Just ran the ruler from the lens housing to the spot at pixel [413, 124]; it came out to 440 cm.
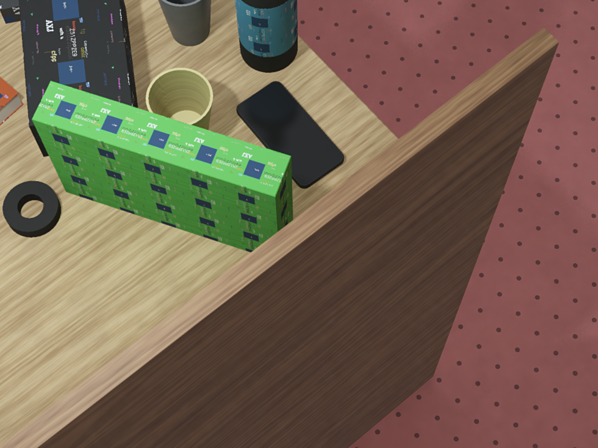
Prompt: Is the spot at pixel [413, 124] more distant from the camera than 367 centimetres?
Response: Yes.

